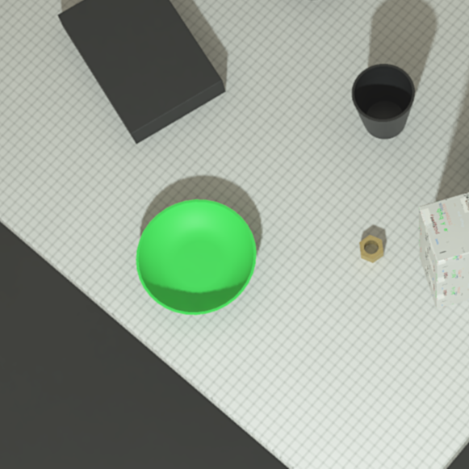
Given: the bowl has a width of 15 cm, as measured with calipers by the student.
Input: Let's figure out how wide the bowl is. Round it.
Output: 15 cm
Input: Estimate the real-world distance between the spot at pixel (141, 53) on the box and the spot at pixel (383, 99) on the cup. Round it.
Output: 32 cm
